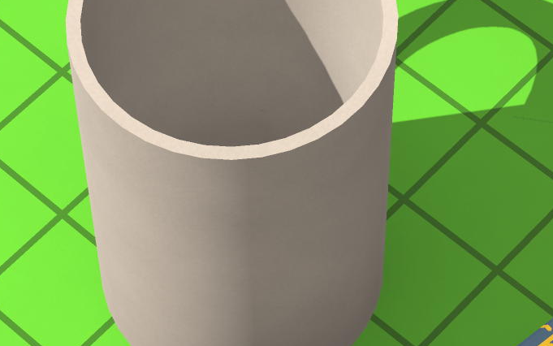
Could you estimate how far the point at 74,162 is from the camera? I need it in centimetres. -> Along the camera's viewing axis, the point at 74,162 is 59 cm out.
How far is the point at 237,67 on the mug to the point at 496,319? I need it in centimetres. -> The vector from the point at 237,67 on the mug to the point at 496,319 has a length of 8.5 cm.
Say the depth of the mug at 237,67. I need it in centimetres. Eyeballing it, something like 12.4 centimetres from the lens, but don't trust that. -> The distance from the camera to the mug at 237,67 is 55.8 cm.
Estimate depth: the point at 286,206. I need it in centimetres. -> Measured from the camera, the point at 286,206 is 48.9 cm away.
